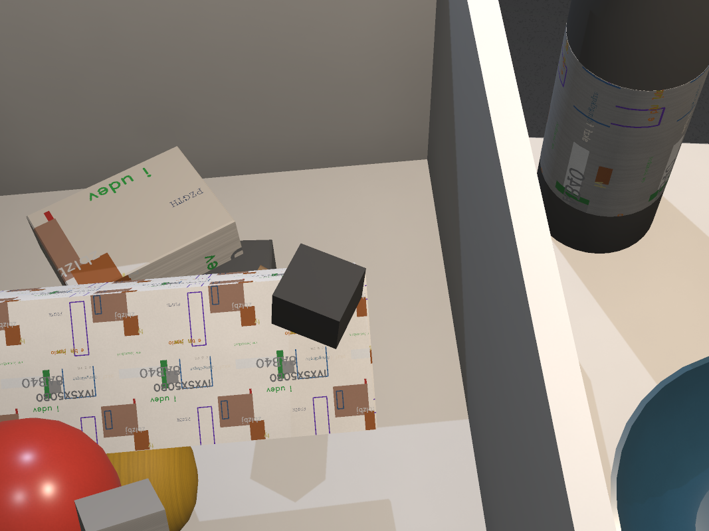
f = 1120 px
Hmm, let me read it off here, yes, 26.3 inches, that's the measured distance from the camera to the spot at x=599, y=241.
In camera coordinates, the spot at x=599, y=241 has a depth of 26.3 inches.
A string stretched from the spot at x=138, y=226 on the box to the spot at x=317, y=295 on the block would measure 6.7 inches.
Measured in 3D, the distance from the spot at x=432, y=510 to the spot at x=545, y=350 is 8.6 inches.
